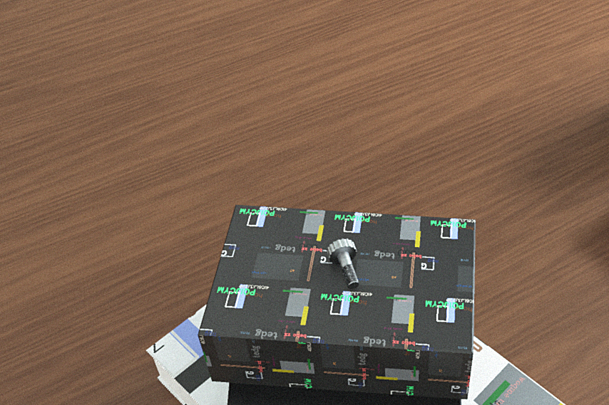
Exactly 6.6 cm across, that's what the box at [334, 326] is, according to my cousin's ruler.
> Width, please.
6.6 cm
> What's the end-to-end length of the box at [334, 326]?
9.3 cm
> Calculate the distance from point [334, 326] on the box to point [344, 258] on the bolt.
2.5 cm
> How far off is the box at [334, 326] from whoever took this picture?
28.3 cm
